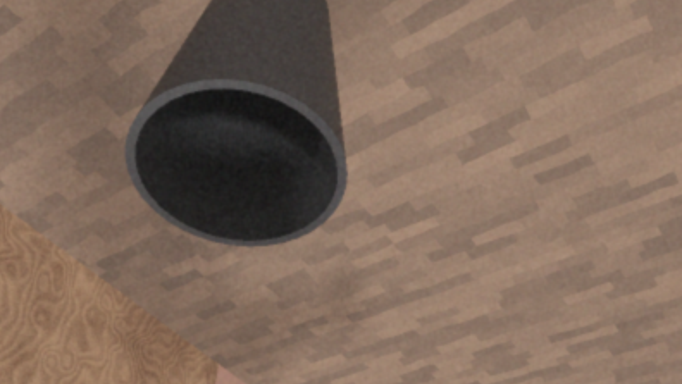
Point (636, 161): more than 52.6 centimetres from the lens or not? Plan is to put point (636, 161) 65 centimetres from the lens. no
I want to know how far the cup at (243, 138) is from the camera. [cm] 25.9 centimetres
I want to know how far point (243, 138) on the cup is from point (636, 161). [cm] 19.7 centimetres
